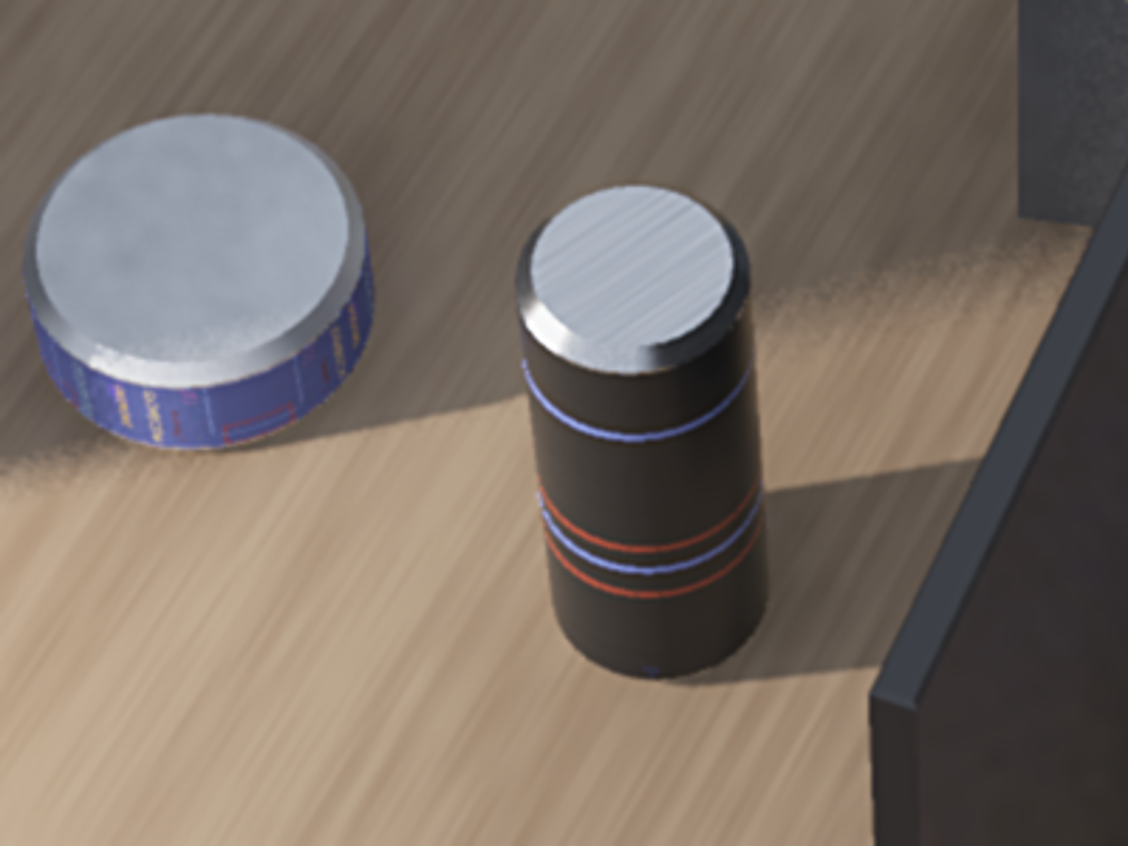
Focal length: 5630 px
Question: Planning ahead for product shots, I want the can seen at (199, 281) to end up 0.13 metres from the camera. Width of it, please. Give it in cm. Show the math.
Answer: Distance from the camera: about 139.0 cm
Endpoints: (31, 315), (366, 248)
Apparent size = sqrt((366 - 31)^2 + (315 - 248)^2) = 342 px
Actual size = distance from the camera * apparent size / focal length = 139.0 * 342 / 5630 = 8.4 cm
